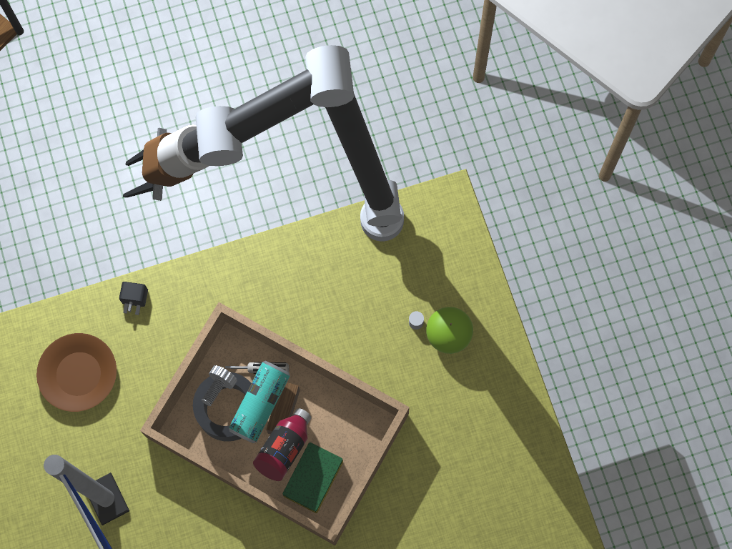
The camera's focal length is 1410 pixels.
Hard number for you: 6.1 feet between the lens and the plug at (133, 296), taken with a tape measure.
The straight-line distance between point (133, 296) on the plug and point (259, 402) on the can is 0.8 feet.
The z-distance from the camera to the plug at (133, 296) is 6.1 feet.
